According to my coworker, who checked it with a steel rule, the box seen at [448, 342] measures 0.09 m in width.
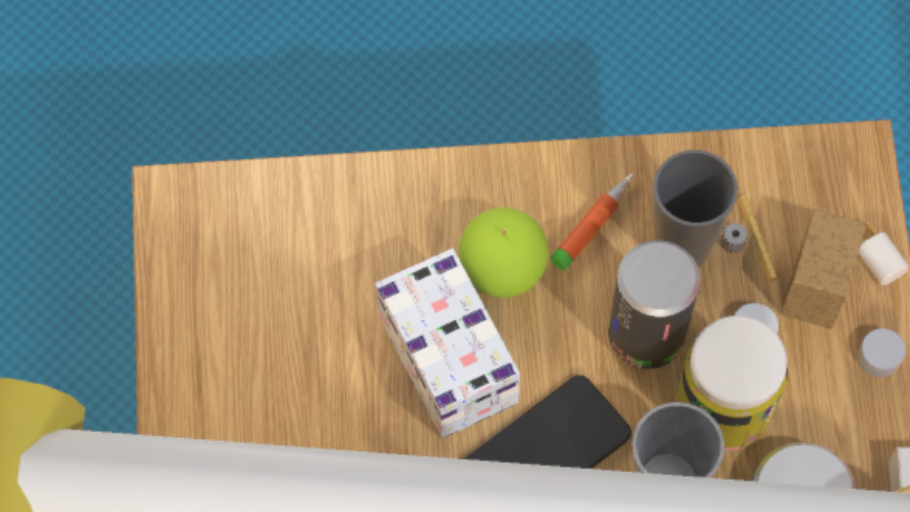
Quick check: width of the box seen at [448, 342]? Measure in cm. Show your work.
Real span = 9.0 cm (from the question)
So the width is 9.0 cm.
